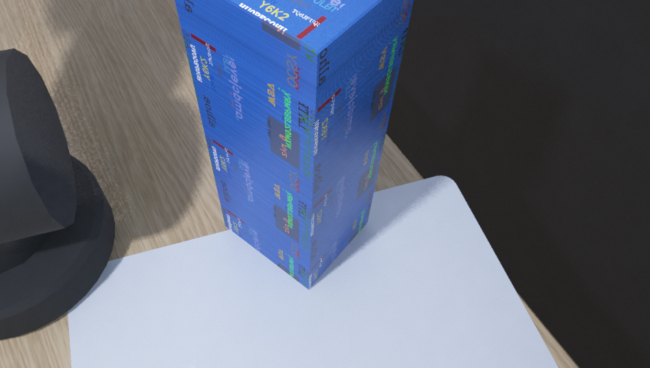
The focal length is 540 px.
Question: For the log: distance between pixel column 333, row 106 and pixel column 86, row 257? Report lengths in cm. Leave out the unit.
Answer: 20.2

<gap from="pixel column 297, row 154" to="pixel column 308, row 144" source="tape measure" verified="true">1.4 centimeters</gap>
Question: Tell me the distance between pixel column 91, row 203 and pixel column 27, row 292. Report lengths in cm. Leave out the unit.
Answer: 6.4

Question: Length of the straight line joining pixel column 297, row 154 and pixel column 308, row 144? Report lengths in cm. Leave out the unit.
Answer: 1.4

